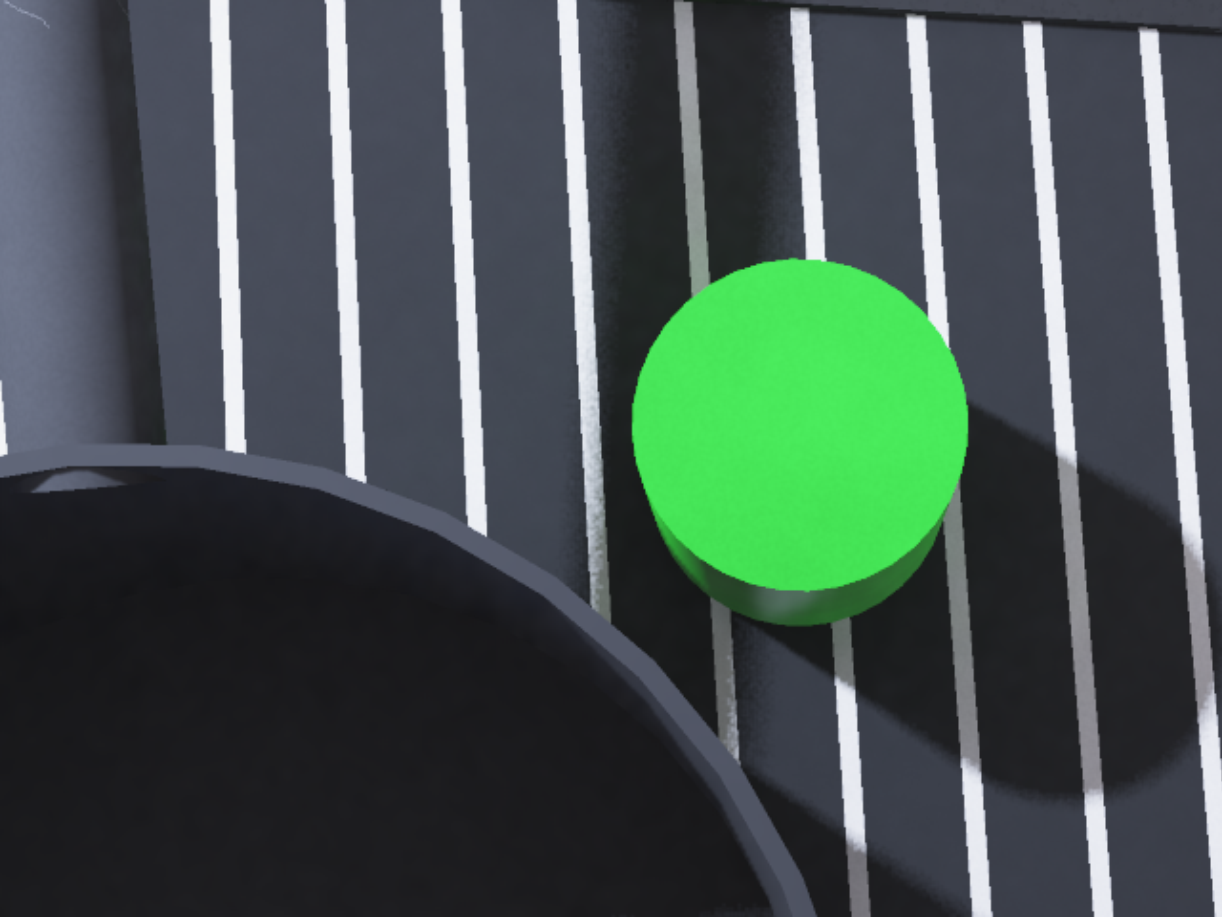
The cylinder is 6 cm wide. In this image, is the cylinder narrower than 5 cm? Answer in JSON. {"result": false}
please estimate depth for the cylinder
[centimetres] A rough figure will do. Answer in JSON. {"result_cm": 53}
